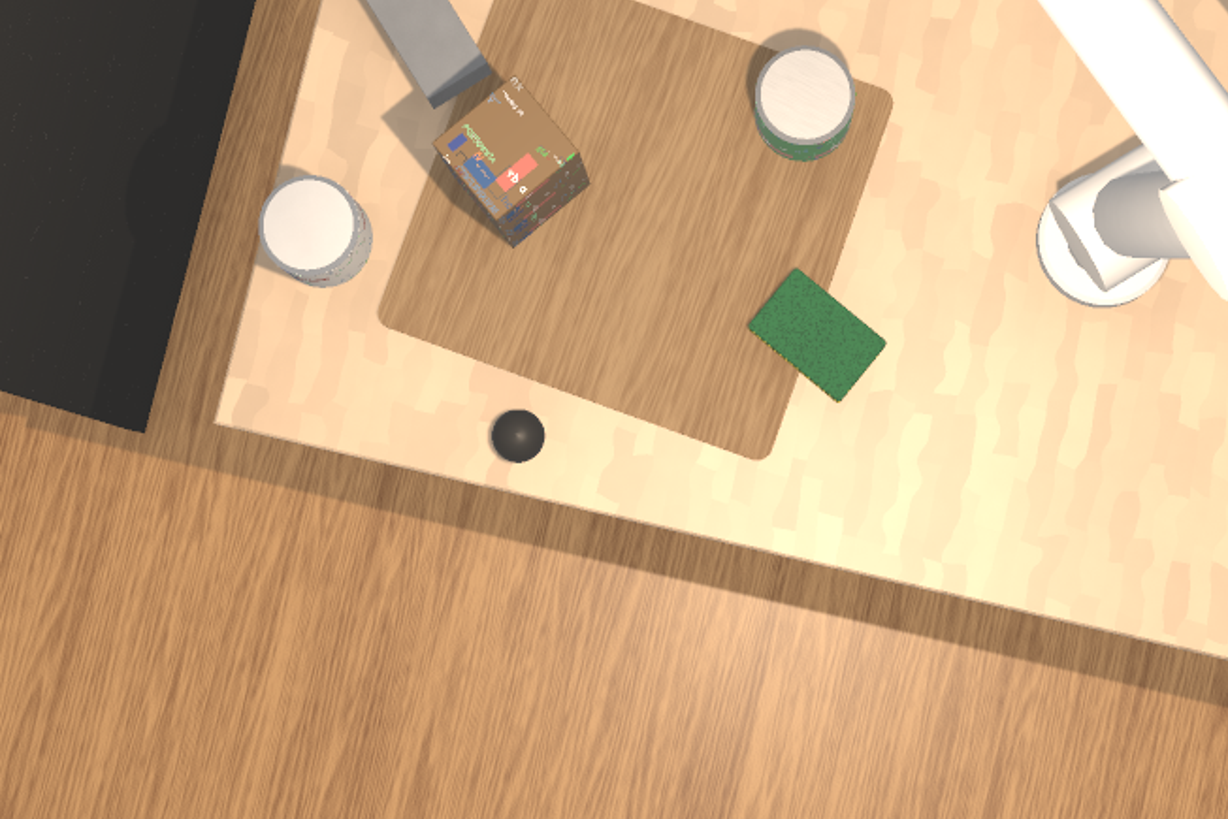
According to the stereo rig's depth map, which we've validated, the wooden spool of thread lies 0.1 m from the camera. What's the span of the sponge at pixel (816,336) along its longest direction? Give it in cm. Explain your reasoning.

Distance ≈ 281.9 cm
Opposite edges: (772, 298), (862, 372)
Span in pixels = √((862 − 772)² + (372 − 298)²) = 117 px
Focal length ≈ 3770 px
True span = distance × span in pixels / focal length = 281.9 × 117 / 3770 = 8.7 cm
